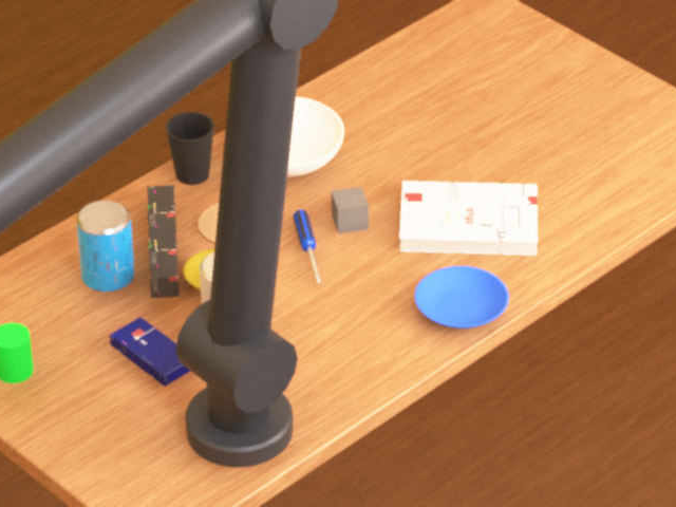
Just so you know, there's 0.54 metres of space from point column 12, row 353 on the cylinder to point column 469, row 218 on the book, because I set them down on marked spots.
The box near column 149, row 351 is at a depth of 2.77 metres.
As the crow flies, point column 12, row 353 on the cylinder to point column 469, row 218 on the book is 0.54 metres.
